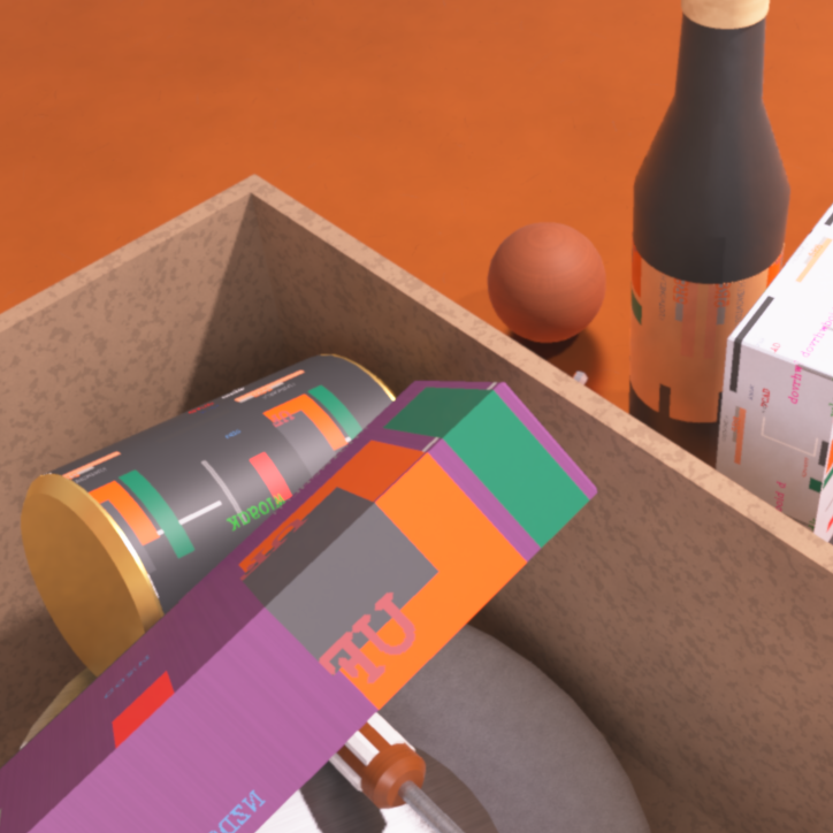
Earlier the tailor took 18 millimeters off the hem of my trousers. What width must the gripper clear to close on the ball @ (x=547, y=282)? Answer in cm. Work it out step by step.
Distance ≈ 65.6 cm
Edges: (493, 308), (599, 255)
Apparent span = √((599 − 493)² + (308 − 255)²) = 119 px
Focal length ≈ 1410 px
True span = distance × apparent span / focal length = 65.6 × 119 / 1410 = 5.5 cm
